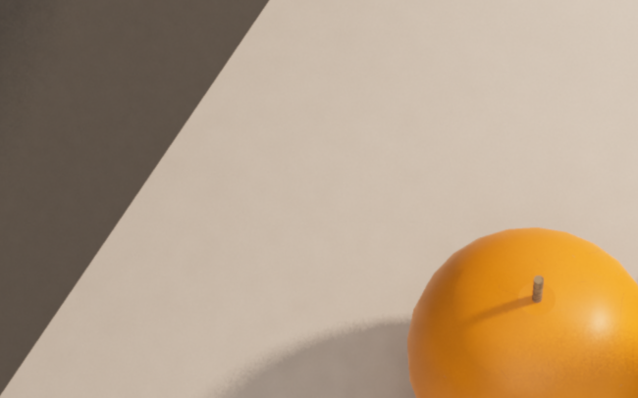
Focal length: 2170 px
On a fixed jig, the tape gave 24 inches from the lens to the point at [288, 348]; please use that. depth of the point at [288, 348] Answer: 24 inches
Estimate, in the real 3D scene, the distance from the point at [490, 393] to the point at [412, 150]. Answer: 4.6 inches
